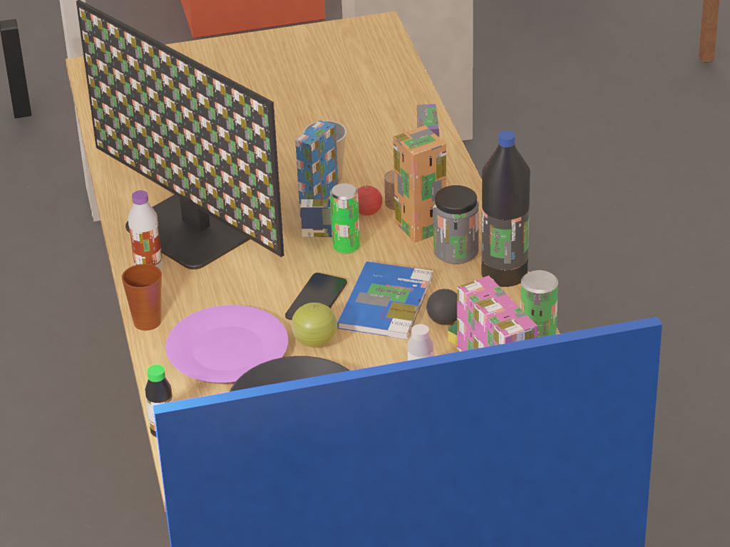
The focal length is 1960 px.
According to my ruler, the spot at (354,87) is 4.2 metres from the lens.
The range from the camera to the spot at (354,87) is 4.2 metres.
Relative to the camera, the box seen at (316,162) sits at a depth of 3.7 metres.
